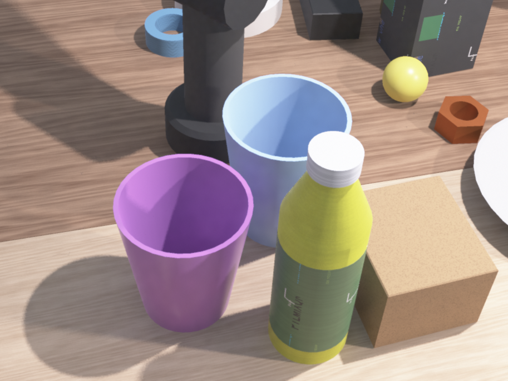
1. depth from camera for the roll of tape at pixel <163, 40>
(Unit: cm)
Its depth is about 74.2 cm.
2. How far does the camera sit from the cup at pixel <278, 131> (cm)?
Approximately 61.3 cm.
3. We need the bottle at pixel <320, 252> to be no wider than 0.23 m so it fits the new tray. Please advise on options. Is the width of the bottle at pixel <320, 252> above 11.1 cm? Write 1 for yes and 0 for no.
0
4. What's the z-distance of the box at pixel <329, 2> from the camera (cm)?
That's 77.9 cm.
